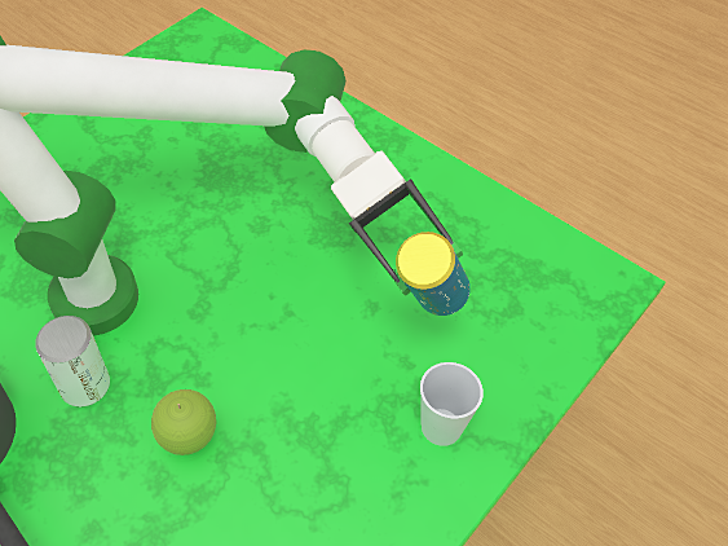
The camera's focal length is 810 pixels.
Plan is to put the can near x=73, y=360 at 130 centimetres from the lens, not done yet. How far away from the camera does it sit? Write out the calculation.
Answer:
Physical size ≈ 6.1 cm
Edge pixels: (49, 373), (97, 349)
Size in the image = √((97 − 49)² + (373 − 349)²) = 54 px
Distance from the camera = focal length × physical size ÷ size in the image = 810 × 6.1 ÷ 54 = 91.5 cm
